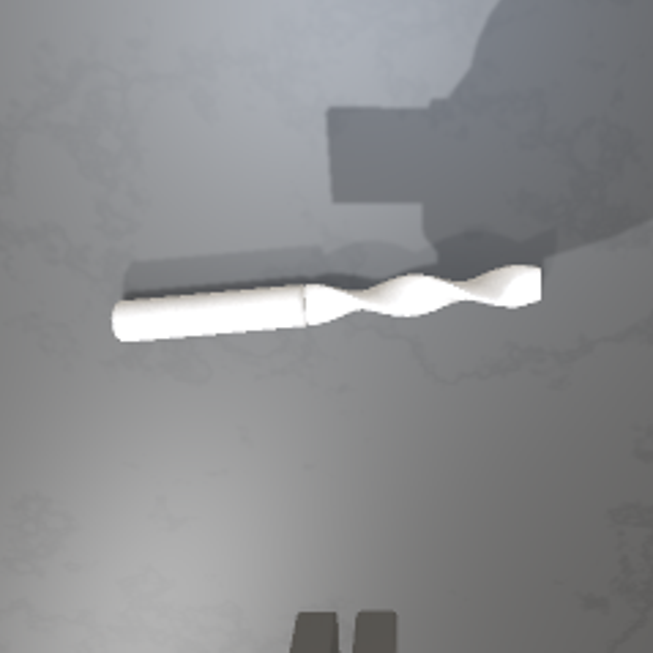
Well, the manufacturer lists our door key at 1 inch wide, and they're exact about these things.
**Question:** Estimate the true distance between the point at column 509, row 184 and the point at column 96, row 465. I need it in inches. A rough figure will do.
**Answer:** The distance is about 6 inches.

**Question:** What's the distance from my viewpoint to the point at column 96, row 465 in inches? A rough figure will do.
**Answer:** The point at column 96, row 465 sits about 10 inches away.

